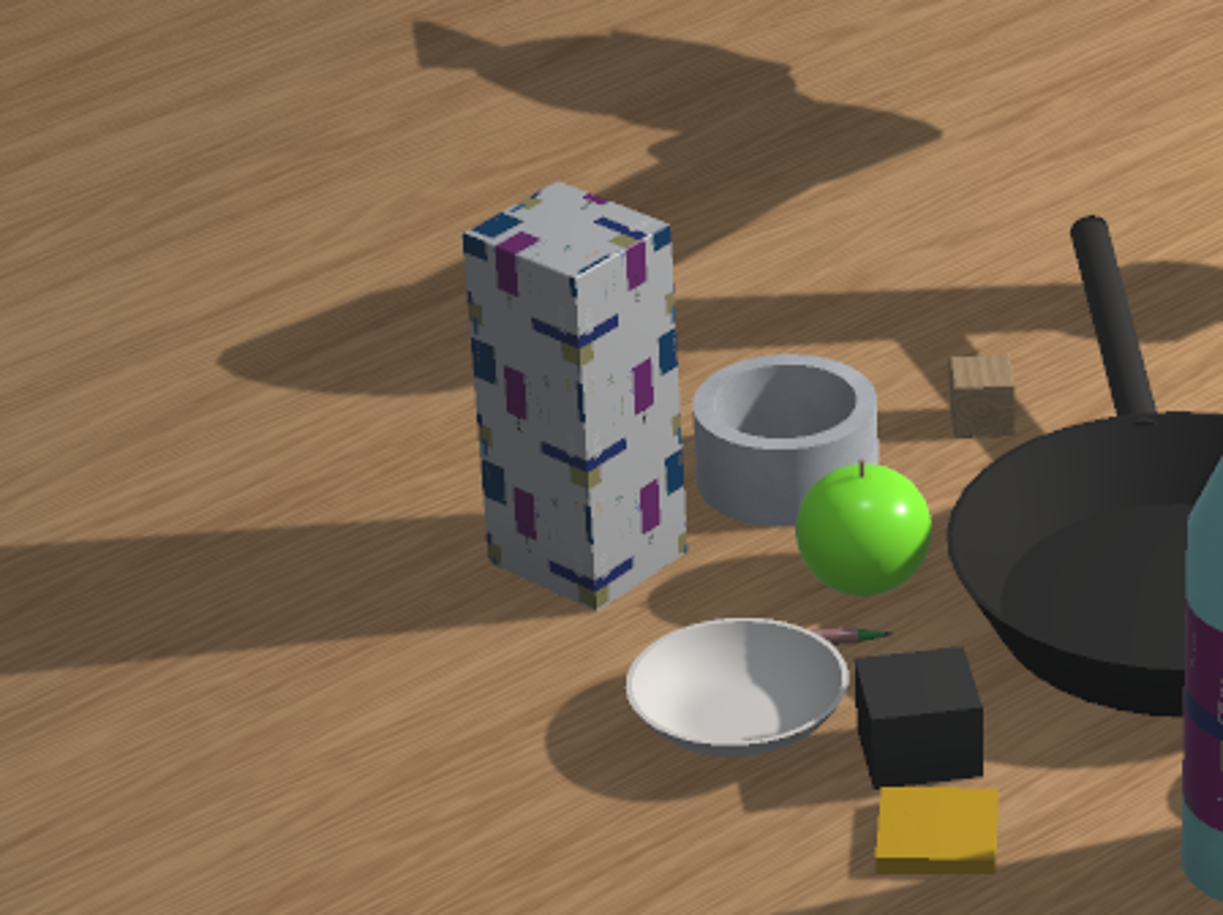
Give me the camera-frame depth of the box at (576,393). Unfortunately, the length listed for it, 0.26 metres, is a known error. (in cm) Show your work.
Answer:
Actual size: about 21.5 cm
Opposite edges: (564, 183), (586, 604)
Size in the image = sqrt((586 - 564)^2 + (604 - 183)^2) = 422 px
Focal length: about 4360 px
Depth = focal length * actual size / size in the image = 4360 * 21.5 / 422 = 222.1 cm
